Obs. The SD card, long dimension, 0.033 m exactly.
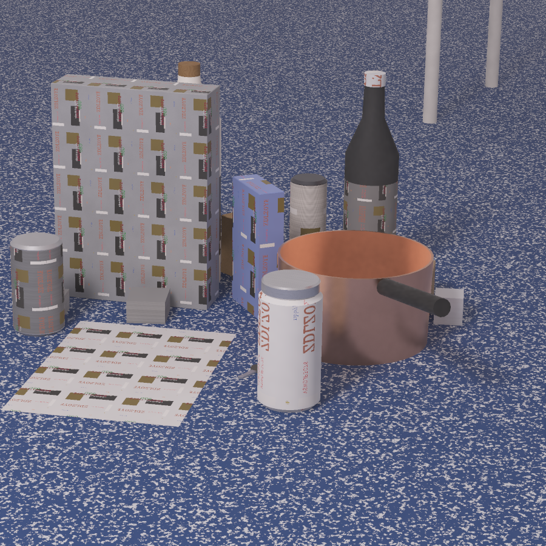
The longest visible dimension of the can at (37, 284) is 0.13 m.
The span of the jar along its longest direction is 0.16 m.
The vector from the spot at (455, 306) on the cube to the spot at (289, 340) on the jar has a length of 0.38 m.
